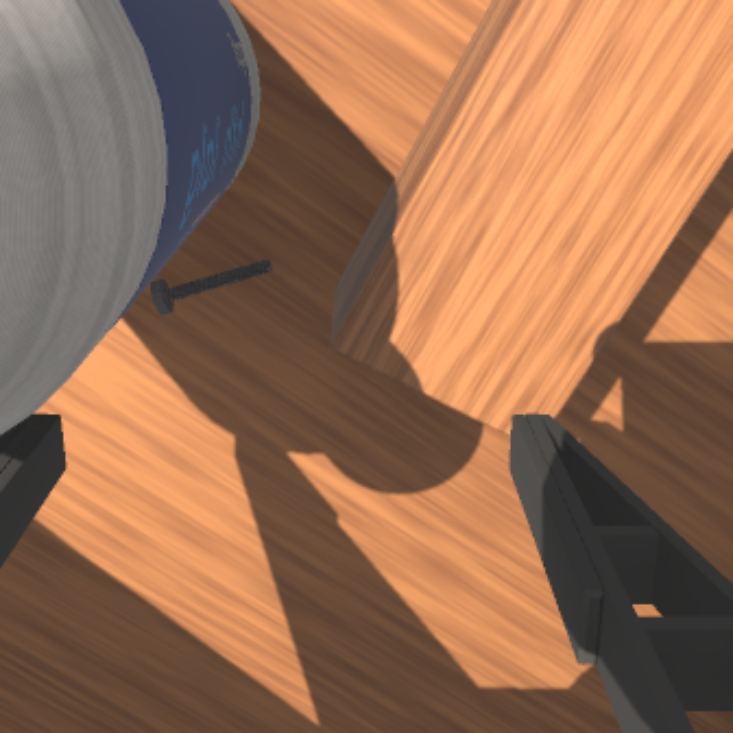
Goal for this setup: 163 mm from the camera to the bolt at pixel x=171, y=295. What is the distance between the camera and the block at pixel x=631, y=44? Around 123 mm.
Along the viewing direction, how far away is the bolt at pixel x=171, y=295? Around 170 mm.
